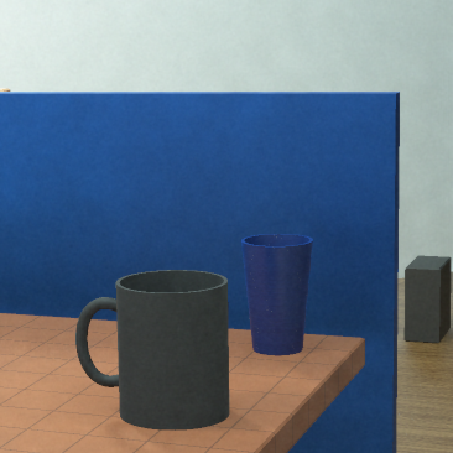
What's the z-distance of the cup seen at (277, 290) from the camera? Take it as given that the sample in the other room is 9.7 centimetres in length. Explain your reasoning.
Real size ≈ 11.9 cm
Opposite edges: (277, 234), (277, 354)
Size in the image = 354 - 234 = 120 px
Focal length ≈ 1490 px
Distance = focal length · real size / size in the image = 1490 · 11.9 / 120 = 147.8 cm
